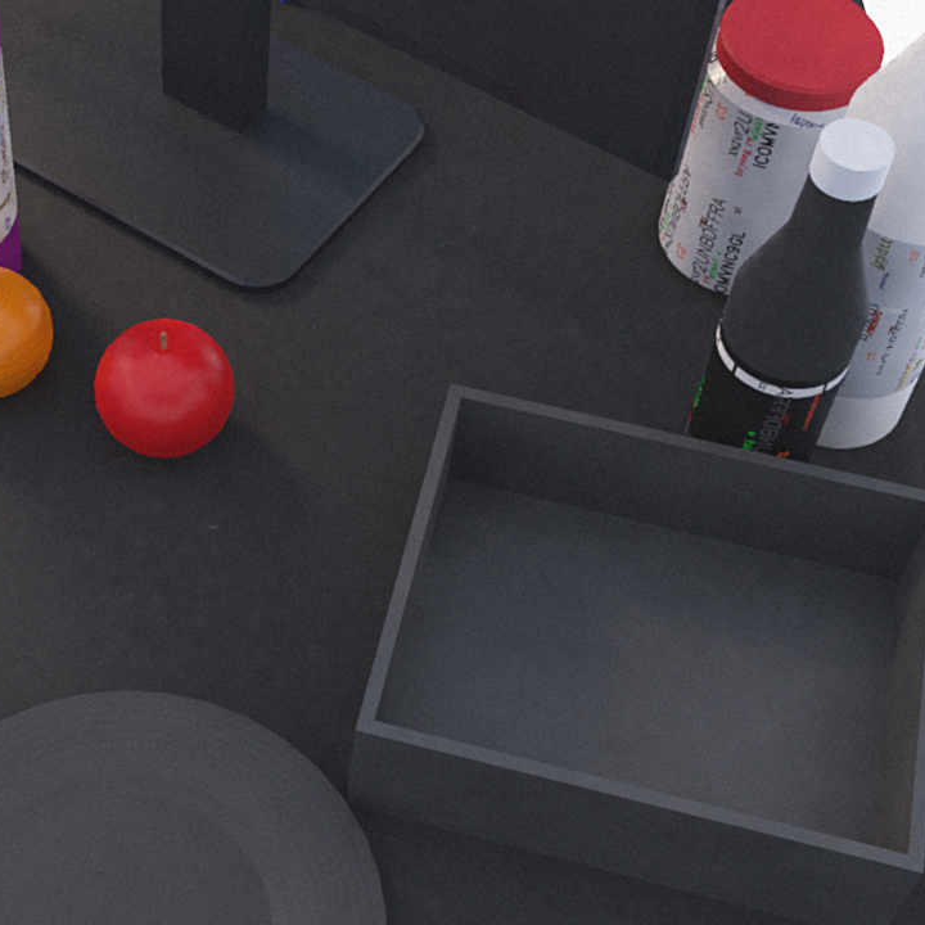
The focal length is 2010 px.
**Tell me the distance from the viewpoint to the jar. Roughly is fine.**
97 cm

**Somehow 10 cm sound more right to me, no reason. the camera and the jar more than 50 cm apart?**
yes

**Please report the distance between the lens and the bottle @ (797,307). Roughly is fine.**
86 cm

